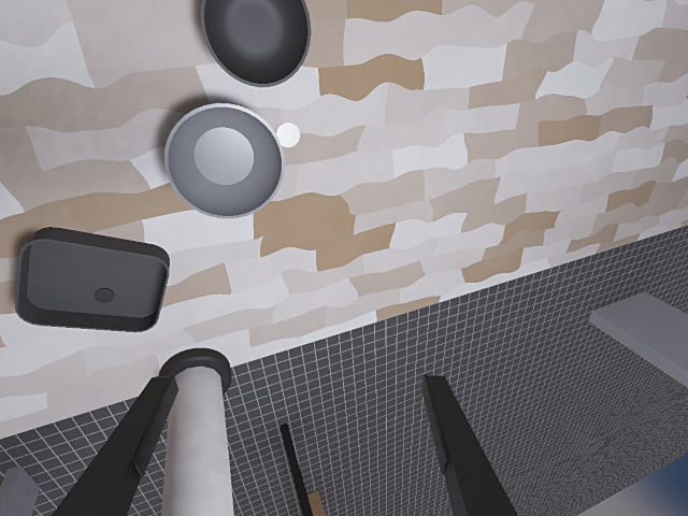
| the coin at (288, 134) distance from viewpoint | 0.393m |
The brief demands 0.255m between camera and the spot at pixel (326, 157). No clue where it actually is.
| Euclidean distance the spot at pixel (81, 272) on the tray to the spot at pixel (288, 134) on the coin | 0.258m |
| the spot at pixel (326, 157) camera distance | 0.422m |
